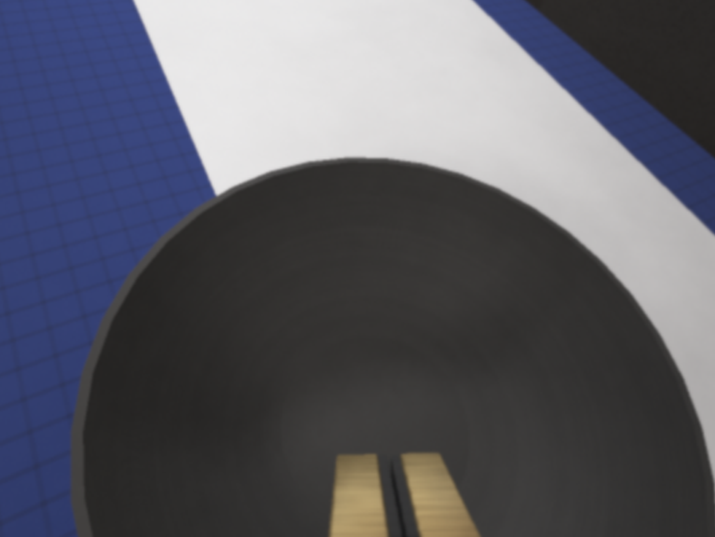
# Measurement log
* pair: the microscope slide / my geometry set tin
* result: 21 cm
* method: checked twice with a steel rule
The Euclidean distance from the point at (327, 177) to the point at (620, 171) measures 23 cm.
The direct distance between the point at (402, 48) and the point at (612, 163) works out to 18 cm.
